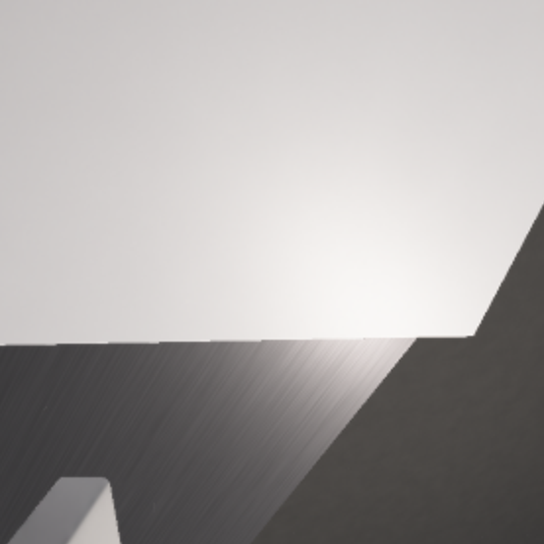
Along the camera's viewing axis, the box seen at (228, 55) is 149 millimetres out.
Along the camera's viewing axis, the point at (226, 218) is 176 millimetres out.
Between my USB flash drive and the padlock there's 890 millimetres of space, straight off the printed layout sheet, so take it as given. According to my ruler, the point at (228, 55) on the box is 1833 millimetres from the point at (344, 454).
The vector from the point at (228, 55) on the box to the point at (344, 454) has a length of 1833 millimetres.
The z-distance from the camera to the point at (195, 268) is 183 millimetres.
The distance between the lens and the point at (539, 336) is 1785 millimetres.
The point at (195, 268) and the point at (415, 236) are 72 millimetres apart.
